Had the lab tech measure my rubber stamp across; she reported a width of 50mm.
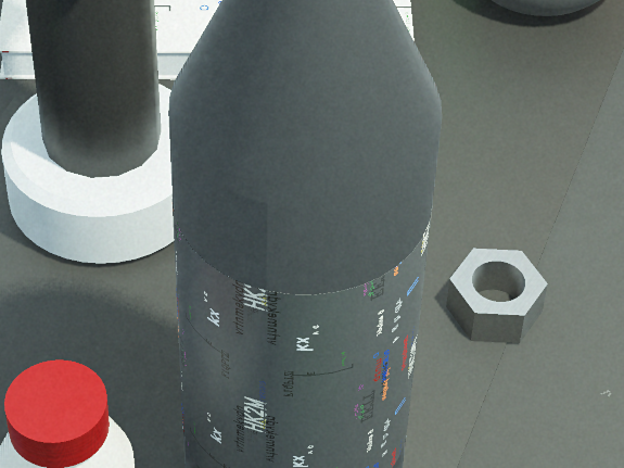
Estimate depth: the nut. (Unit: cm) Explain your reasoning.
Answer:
Real size ≈ 3.6 cm
Edge pixels: (448, 292), (543, 299)
Apparent size = √((543 − 448)² + (299 − 292)²) = 95 px
Focal length ≈ 1770 px
Depth = focal length × real size / apparent size = 1770 × 3.6 / 95 = 67.1 cm
